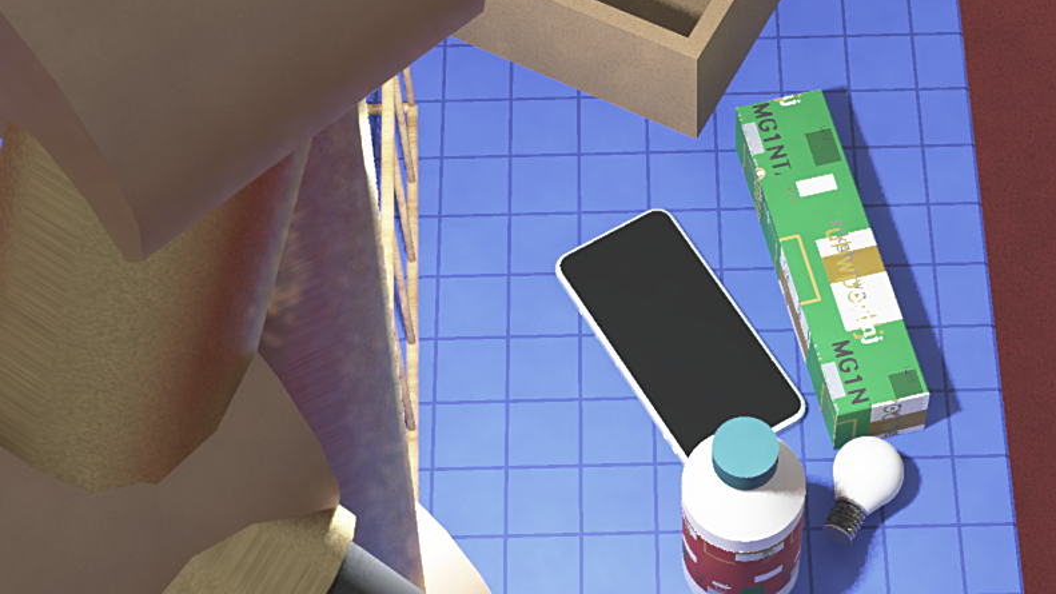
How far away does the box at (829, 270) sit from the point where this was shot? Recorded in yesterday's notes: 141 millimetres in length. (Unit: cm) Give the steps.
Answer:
True size: about 14.1 cm (your figure)
Edges: (776, 99), (886, 437)
Apparent size = sqrt((886 - 776)^2 + (437 - 99)^2) = 355 px
Focal length: about 2540 px
Depth = focal length * true size / apparent size = 2540 * 14.1 / 355 = 100.9 cm
